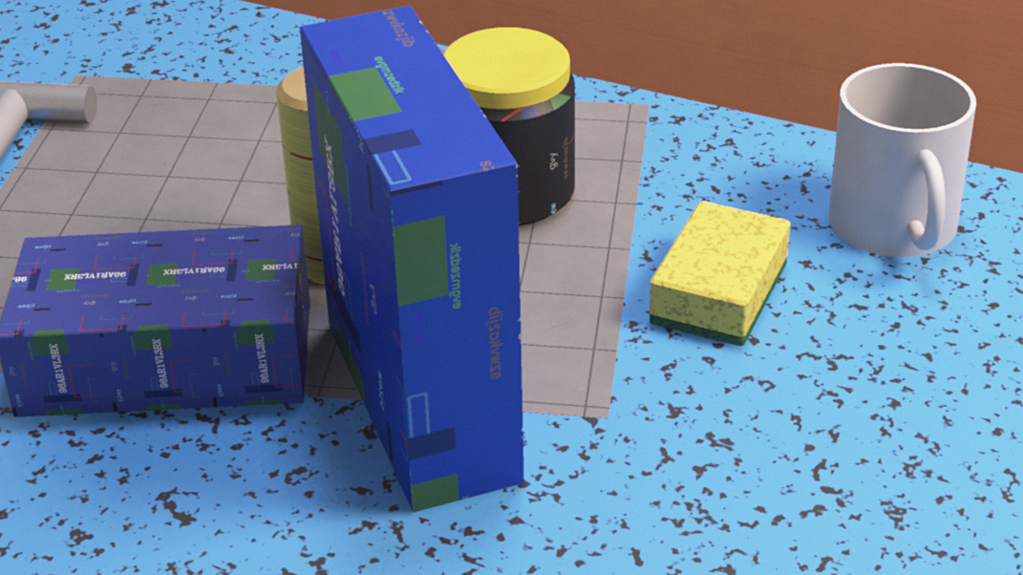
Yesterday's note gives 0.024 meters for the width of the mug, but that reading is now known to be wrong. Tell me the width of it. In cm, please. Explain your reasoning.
Distance: about 109.3 cm
Edge pixels: (835, 152), (965, 168)
Span in pixels = sqrt((965 - 835)^2 + (168 - 152)^2) = 131 px
Focal length: about 1770 px
Actual span = distance * span in pixels / focal length = 109.3 * 131 / 1770 = 8.1 cm
